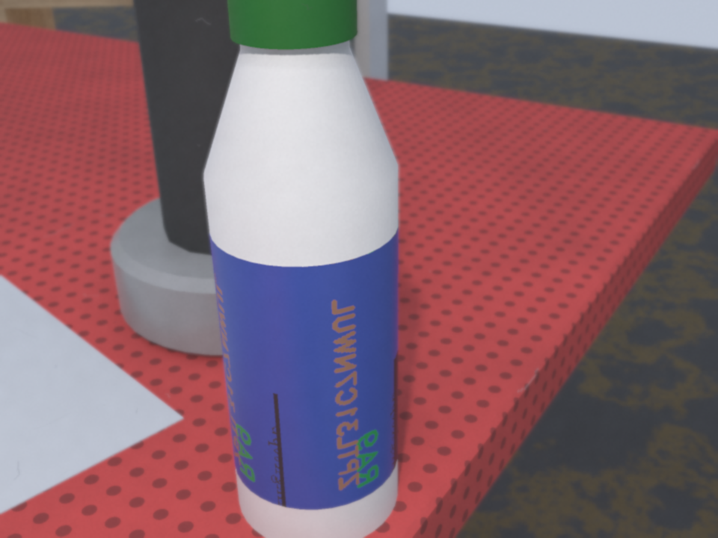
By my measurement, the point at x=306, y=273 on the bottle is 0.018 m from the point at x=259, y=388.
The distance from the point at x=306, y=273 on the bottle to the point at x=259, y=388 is 0.018 m.
